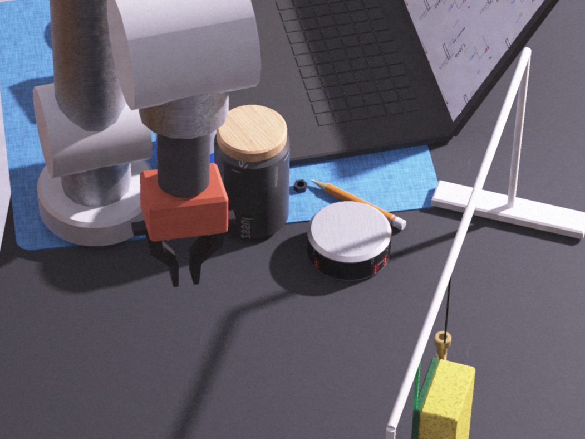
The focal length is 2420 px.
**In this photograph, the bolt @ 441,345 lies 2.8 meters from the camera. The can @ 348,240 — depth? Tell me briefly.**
That's 3.05 meters.

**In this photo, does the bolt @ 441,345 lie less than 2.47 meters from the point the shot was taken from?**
nope

